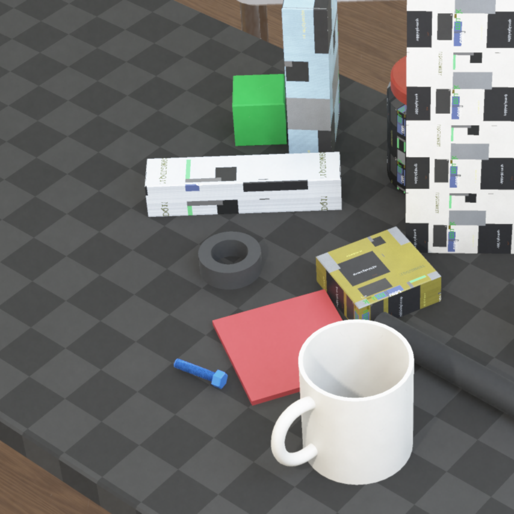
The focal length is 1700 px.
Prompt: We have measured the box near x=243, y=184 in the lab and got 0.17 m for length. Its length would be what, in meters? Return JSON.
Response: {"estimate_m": 0.17}

